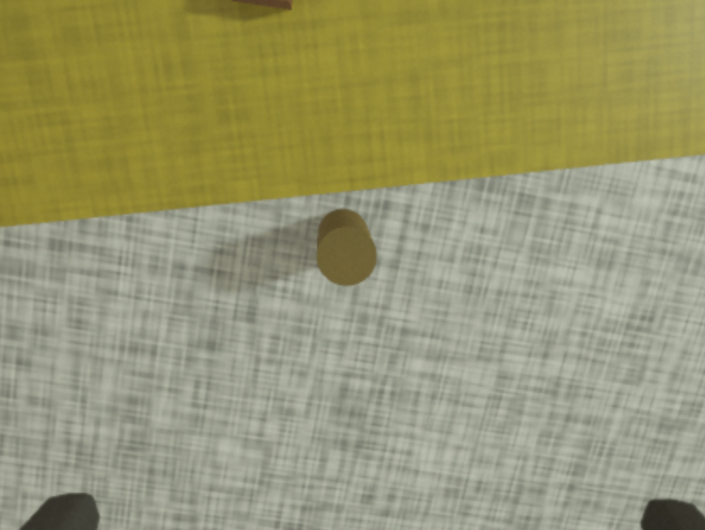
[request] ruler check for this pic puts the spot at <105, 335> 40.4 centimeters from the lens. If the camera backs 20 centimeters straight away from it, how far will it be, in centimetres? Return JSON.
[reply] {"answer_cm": 60.4}
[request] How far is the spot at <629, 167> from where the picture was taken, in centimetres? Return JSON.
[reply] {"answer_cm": 39.3}
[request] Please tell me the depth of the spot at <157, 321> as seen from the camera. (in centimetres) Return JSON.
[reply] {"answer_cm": 40.3}
